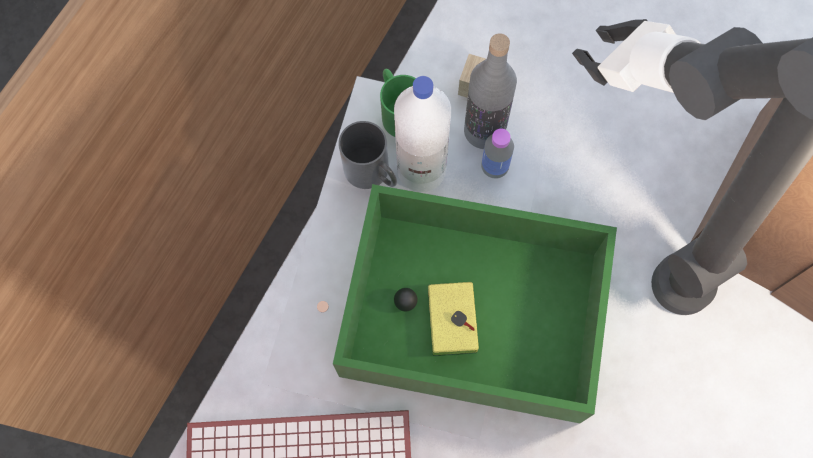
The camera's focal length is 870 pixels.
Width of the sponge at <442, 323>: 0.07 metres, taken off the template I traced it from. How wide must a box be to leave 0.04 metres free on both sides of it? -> 0.15 metres
